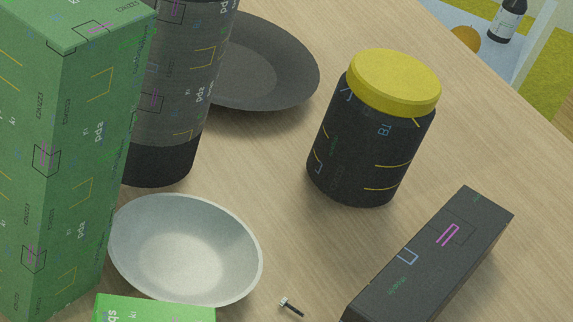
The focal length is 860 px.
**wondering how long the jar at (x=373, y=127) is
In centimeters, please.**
I make the jar at (x=373, y=127) about 12cm.

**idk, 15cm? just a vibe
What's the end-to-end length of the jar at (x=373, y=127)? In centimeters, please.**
It measures roughly 12cm.

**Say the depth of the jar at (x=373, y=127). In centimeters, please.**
Maybe 61.1cm.

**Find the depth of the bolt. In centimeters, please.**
Somewhere near 57.1cm.

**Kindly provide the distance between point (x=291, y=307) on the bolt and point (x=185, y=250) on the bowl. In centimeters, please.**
roughly 8.2cm

